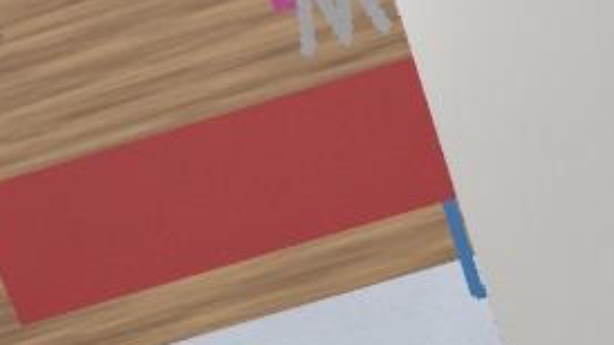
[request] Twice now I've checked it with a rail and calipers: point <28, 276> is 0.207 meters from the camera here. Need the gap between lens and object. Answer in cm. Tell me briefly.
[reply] Point <28, 276> sits 20.7 centimetres from the camera.
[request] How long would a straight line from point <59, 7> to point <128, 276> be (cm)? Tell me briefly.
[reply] A straight line from point <59, 7> to point <128, 276> would be 4.5 centimetres long.
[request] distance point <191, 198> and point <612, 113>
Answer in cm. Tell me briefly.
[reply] The vector from point <191, 198> to point <612, 113> has a length of 6.9 centimetres.
